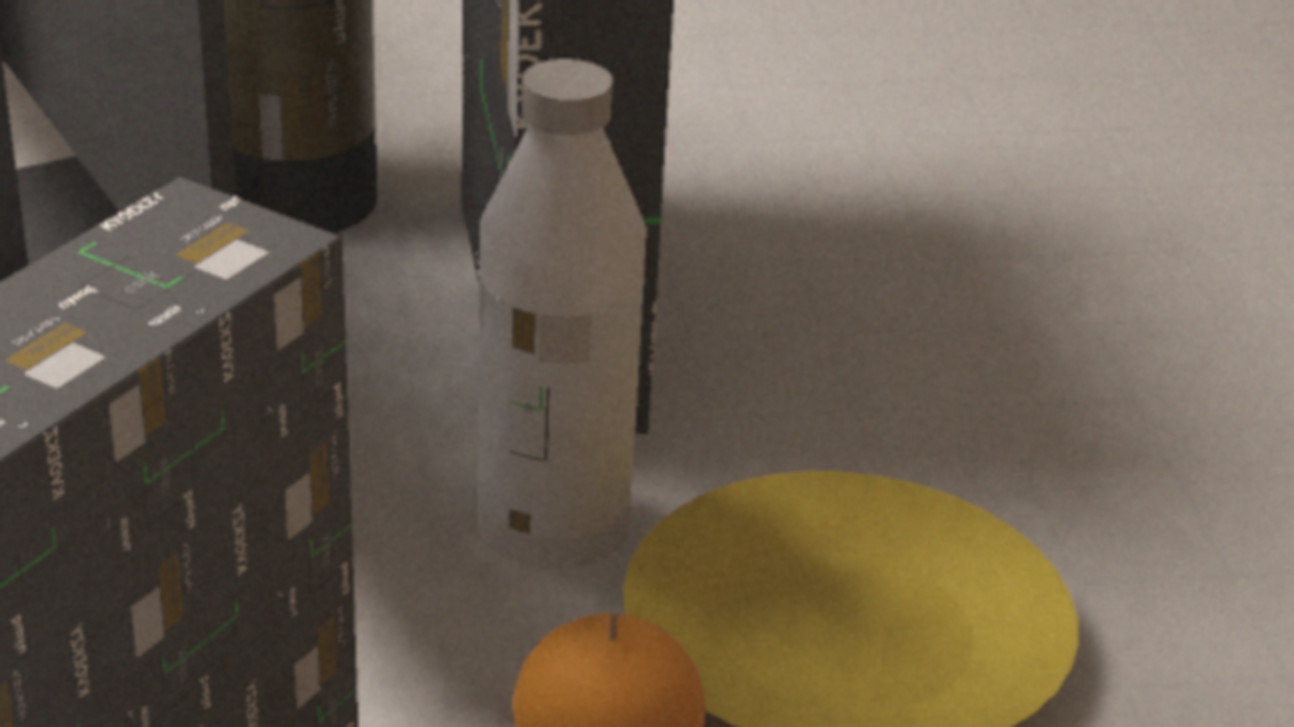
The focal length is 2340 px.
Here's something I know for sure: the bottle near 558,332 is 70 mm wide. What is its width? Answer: 70 mm
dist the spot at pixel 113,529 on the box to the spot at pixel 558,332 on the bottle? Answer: roughly 290 mm
